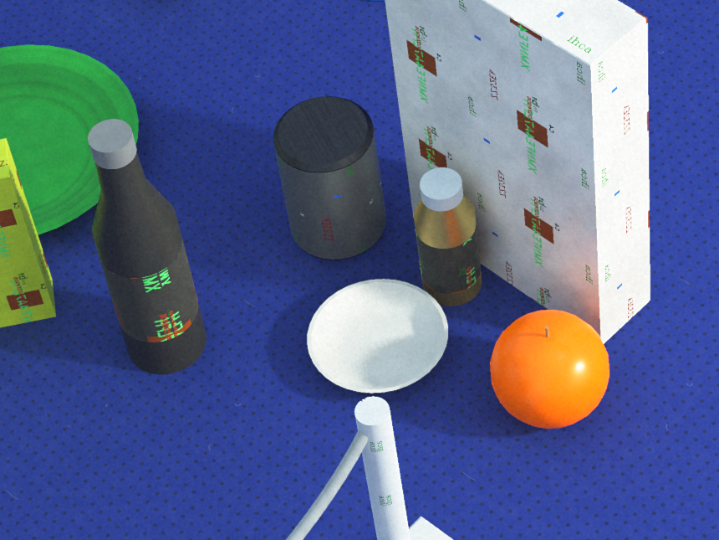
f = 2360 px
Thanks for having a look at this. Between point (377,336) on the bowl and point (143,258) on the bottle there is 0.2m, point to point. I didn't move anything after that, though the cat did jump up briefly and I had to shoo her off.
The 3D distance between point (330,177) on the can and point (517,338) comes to 0.2m.
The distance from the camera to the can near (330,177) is 1.7m.
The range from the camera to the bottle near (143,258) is 1.6m.
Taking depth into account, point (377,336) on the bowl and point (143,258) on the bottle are 0.2m apart.
